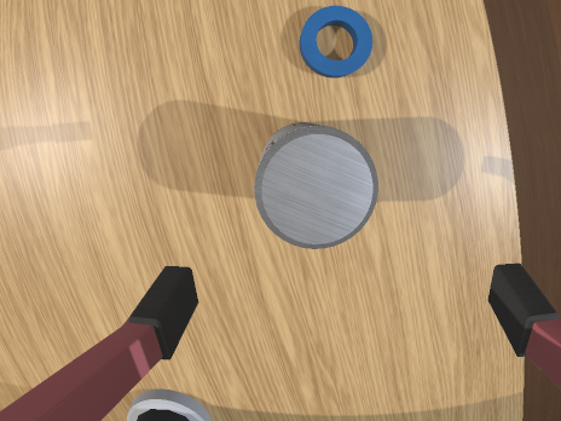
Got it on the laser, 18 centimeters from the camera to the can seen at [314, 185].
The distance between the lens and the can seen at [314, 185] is 18 centimeters.
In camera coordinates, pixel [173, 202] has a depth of 28.9 centimeters.
